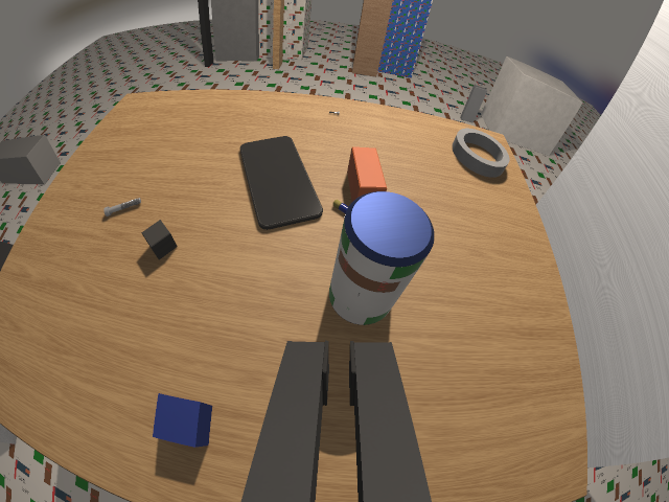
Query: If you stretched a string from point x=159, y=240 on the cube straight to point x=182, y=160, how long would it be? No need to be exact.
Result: about 16 centimetres
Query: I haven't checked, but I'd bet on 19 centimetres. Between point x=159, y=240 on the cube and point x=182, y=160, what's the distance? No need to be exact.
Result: about 16 centimetres
